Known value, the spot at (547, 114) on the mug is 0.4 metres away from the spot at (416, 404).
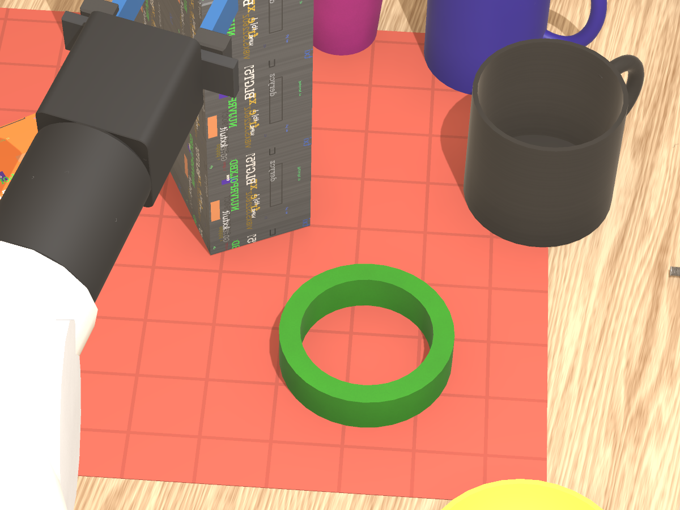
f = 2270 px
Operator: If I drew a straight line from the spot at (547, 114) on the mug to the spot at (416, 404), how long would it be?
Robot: It's 0.4 metres.
